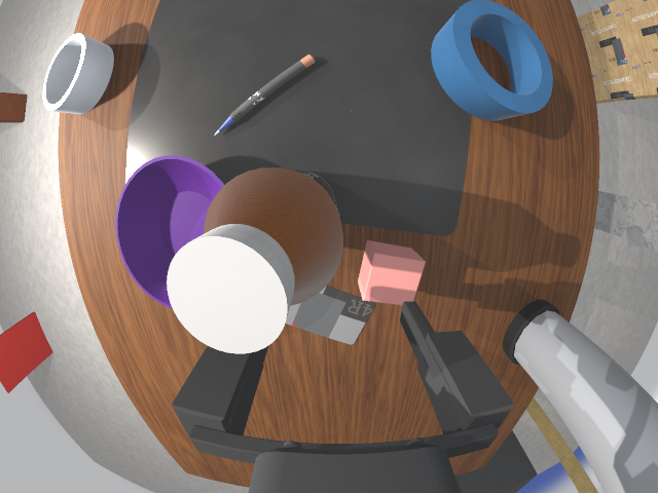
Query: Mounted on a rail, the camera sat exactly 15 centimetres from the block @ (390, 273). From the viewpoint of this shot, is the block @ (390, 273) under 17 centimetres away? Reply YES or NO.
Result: YES
